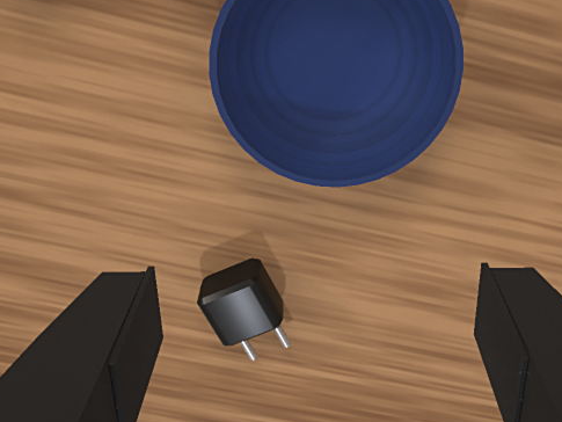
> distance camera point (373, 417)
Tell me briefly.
Along the camera's viewing axis, point (373, 417) is 39.6 cm out.
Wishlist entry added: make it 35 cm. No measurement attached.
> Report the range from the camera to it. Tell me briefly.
Along the camera's viewing axis, point (373, 417) is 39.6 cm out.
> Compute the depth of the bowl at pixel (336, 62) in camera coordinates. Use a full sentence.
The camera is separated from the bowl at pixel (336, 62) by 30.1 cm.
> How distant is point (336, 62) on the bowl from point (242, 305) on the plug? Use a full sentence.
The 3D distance between point (242, 305) on the plug and point (336, 62) on the bowl comes to 12.3 cm.
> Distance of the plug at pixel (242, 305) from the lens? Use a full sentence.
The z-distance from the camera to the plug at pixel (242, 305) is 33.4 cm.
